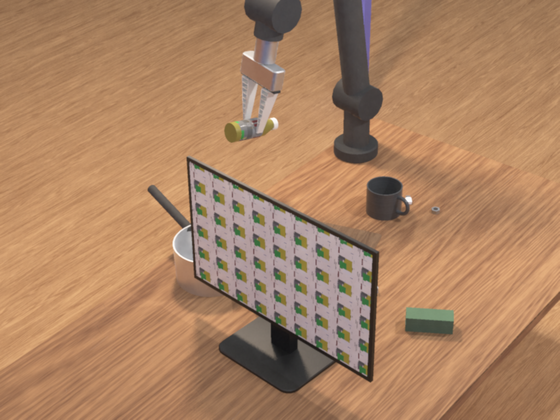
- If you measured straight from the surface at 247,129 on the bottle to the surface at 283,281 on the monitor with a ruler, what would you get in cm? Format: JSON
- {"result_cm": 59}
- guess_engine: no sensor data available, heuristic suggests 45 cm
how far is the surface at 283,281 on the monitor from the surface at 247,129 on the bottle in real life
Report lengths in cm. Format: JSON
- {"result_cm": 59}
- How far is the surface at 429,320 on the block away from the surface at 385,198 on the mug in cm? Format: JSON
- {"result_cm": 44}
